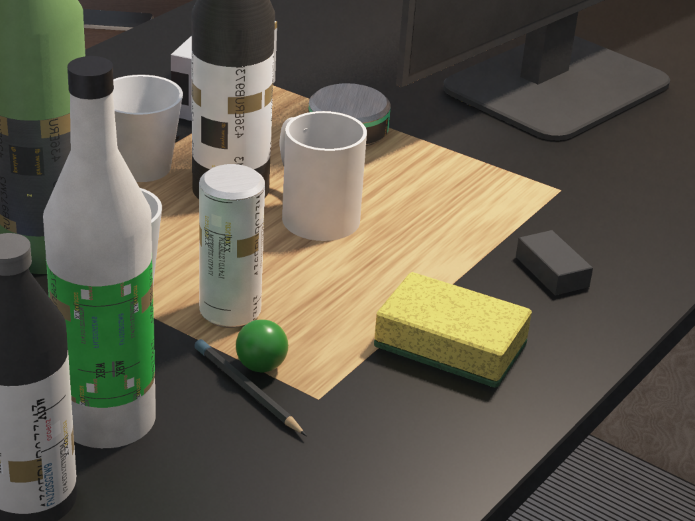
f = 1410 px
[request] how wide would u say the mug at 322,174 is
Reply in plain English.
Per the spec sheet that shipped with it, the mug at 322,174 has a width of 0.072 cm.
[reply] That 0.072 cm doesn't fit this picture. I'd estimate 0.072 metres.
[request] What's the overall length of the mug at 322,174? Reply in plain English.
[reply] I make the mug at 322,174 about 0.121 metres.
